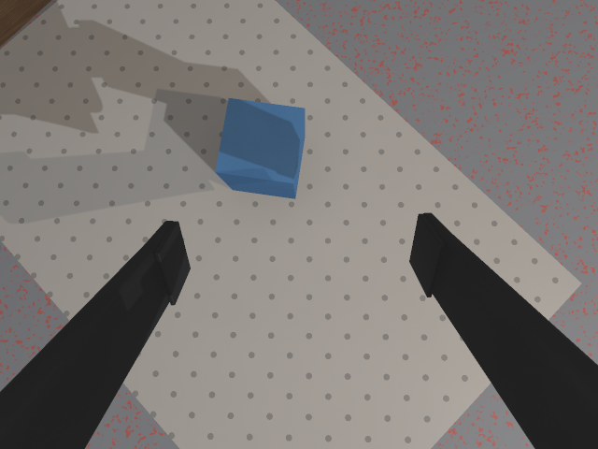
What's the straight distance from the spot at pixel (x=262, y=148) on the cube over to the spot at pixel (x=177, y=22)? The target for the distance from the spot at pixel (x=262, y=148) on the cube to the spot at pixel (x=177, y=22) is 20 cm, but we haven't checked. 14.4 cm
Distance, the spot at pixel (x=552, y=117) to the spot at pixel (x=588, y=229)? 8.3 cm
